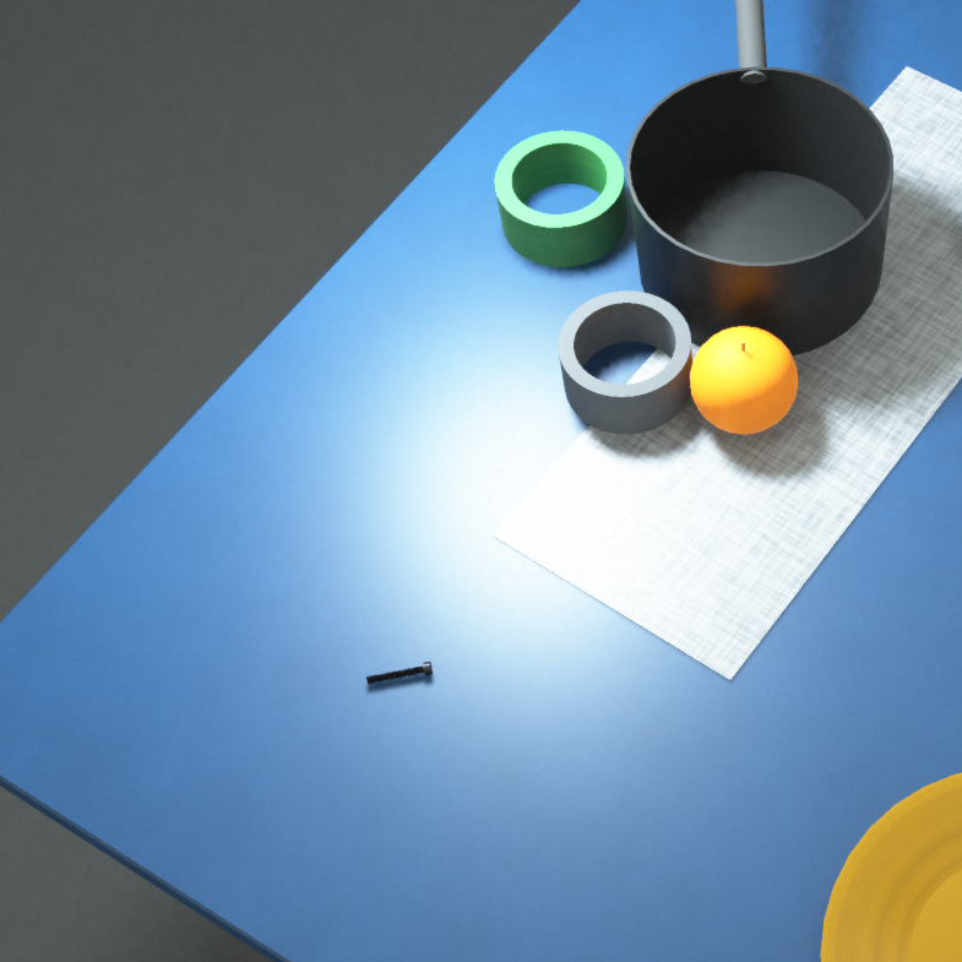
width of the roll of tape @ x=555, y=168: 0.1 m.
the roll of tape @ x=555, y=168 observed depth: 1.5 m.
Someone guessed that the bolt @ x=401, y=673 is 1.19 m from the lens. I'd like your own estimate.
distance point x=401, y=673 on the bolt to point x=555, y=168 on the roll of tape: 0.46 m.
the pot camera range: 1.5 m.
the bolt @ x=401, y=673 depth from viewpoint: 1.26 m.
